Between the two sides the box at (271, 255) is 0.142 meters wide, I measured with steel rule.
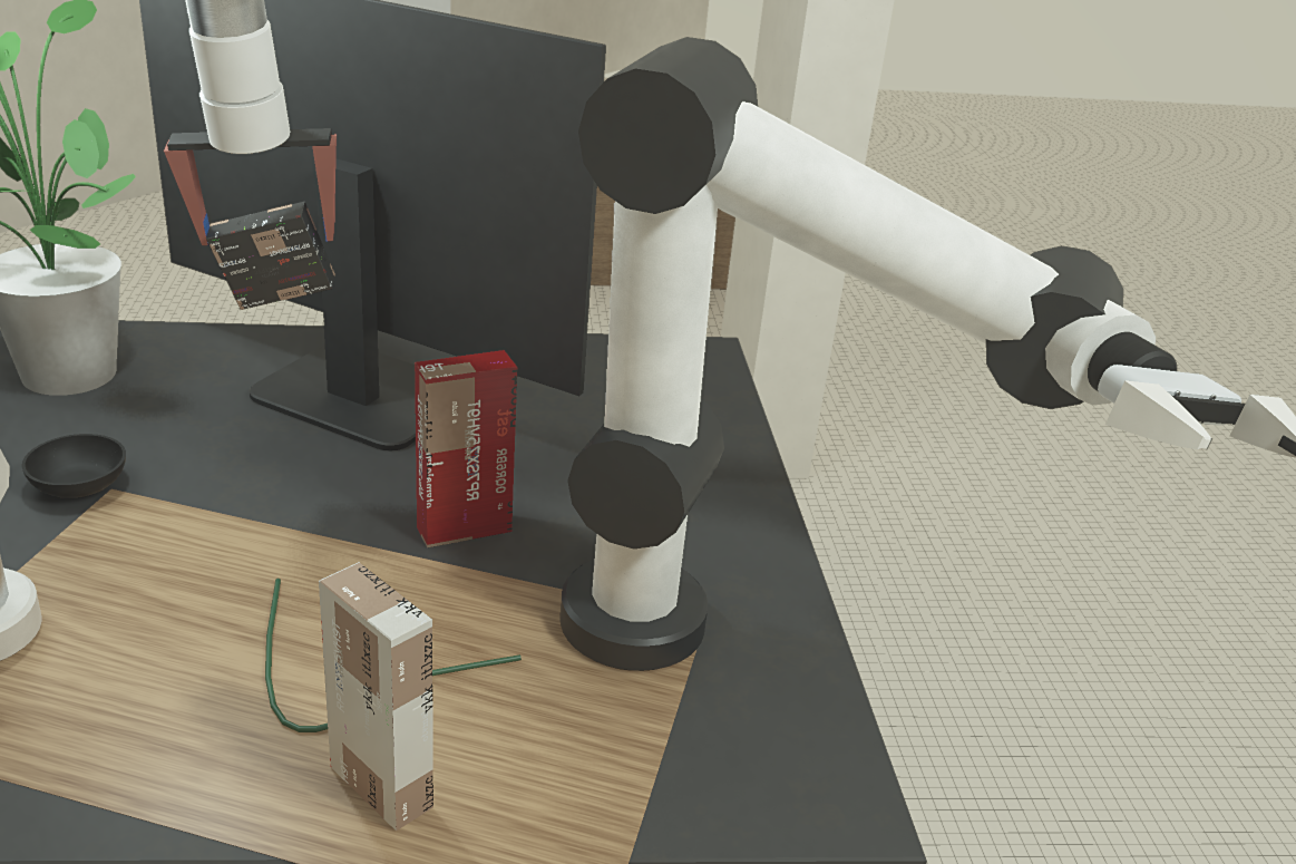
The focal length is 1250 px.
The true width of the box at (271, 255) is 0.142 meters.
